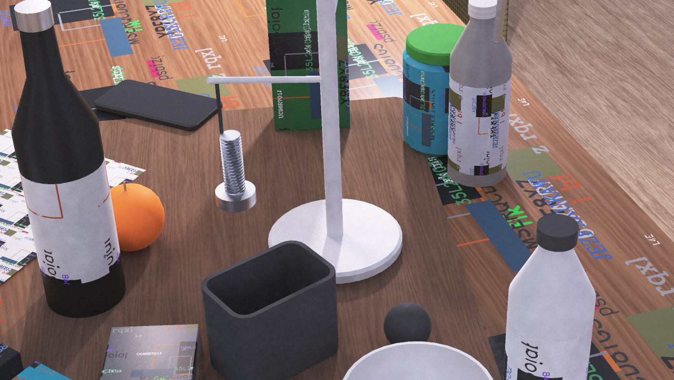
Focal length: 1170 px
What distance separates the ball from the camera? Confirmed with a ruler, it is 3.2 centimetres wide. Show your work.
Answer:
Actual size ≈ 3.2 cm (given)
Edge pixels: (384, 324), (430, 320)
Apparent size = √((430 − 384)² + (324 − 320)²) = 46 px
Depth = focal length × actual size / apparent size = 1170 × 3.2 / 46 = 81.4 cm
